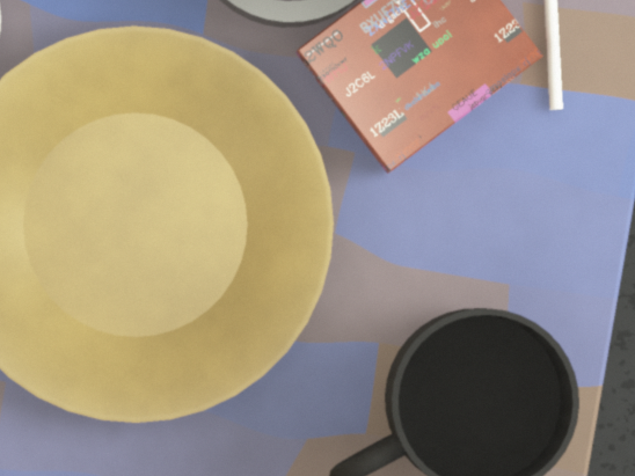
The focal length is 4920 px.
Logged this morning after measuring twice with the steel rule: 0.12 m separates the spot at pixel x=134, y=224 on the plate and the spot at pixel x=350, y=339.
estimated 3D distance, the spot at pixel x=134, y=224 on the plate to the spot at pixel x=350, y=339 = 0.12 m
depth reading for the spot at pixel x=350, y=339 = 2.42 m
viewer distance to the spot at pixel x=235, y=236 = 2.41 m
